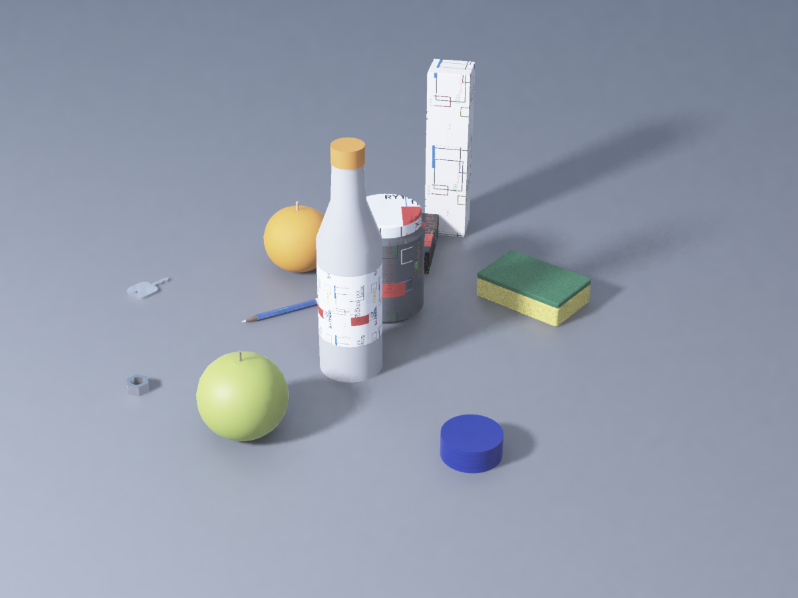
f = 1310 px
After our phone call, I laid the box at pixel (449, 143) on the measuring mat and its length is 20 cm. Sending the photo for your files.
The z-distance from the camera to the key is 138.1 cm.
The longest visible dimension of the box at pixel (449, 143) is 20 cm.
